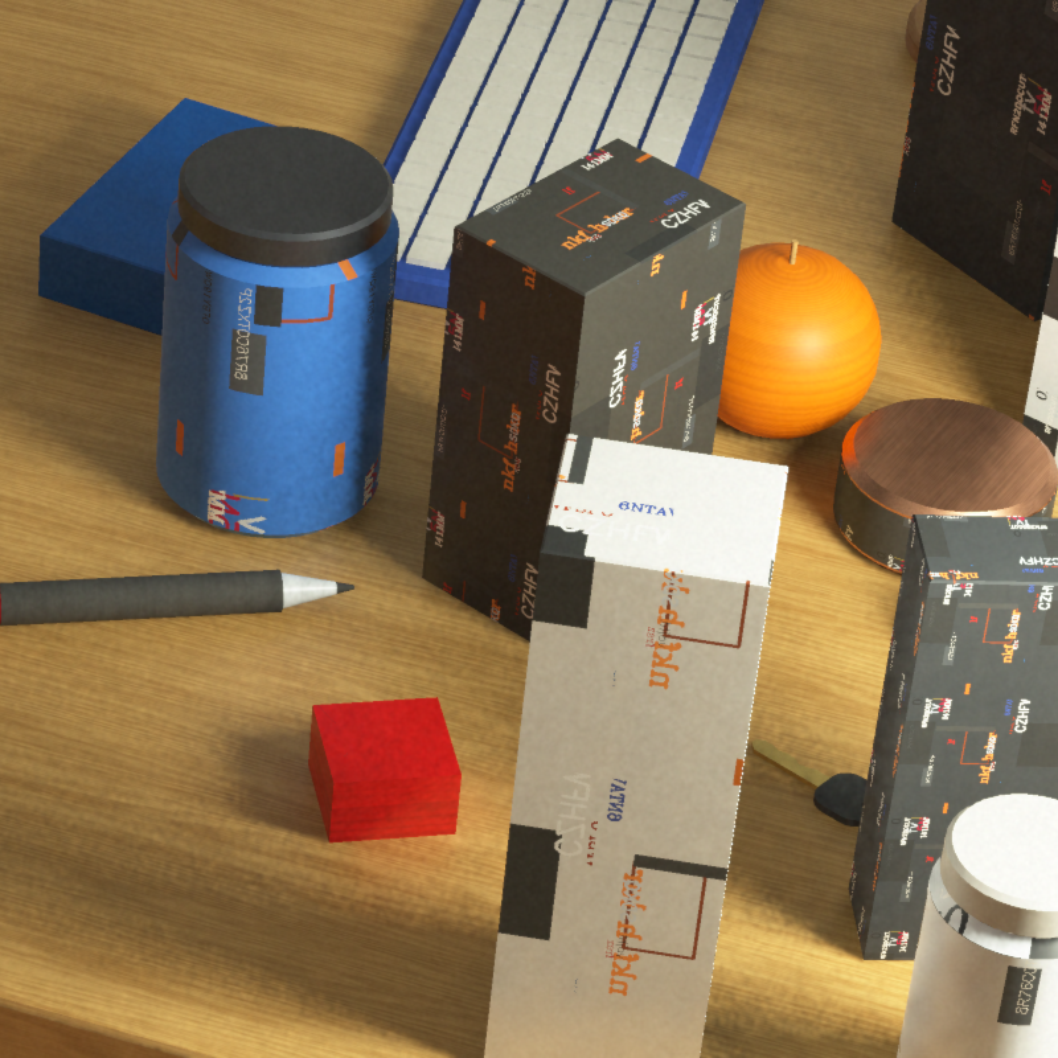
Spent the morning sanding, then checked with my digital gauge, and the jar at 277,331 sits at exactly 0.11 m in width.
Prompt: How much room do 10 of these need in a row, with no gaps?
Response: 1.1 m

